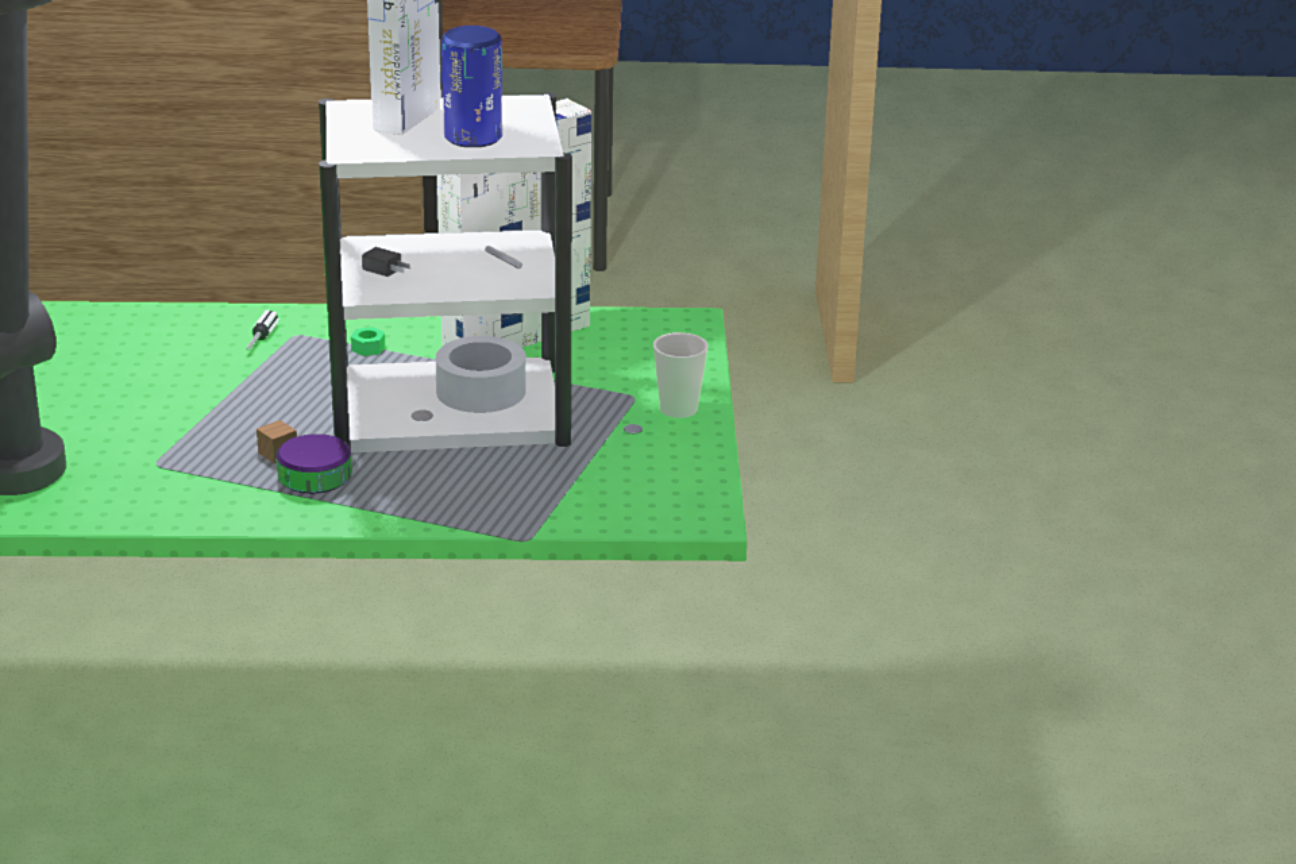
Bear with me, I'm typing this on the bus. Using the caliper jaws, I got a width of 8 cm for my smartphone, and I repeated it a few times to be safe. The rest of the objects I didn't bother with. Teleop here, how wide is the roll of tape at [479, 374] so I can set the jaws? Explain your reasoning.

Depth ≈ 271.0 cm
Endpoints: (436, 374), (524, 374)
Apparent span = 524 - 436 = 88 px
Focal length ≈ 2270 px
Real span = depth × apparent span / focal length = 271.0 × 88 / 2270 = 10.5 cm
